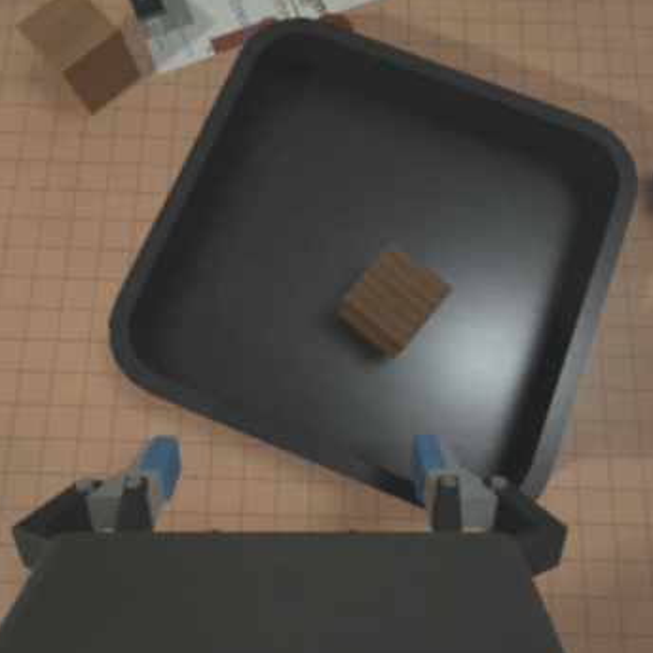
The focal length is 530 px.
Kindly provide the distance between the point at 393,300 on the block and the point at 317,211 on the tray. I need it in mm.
~67 mm
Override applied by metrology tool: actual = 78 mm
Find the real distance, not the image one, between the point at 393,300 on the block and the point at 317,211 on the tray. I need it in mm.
78 mm
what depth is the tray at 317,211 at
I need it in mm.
~290 mm
